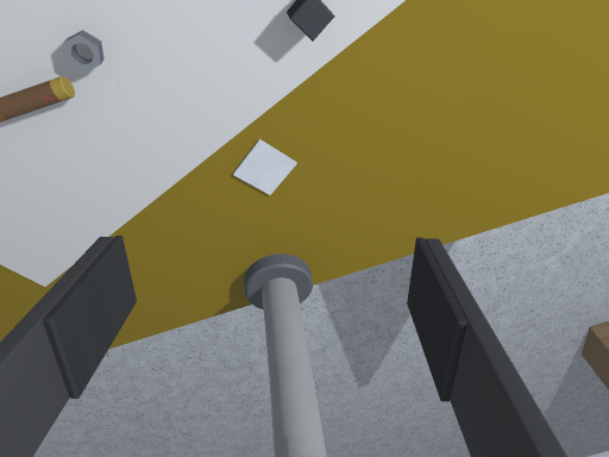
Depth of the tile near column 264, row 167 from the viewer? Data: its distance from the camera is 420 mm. 420 mm
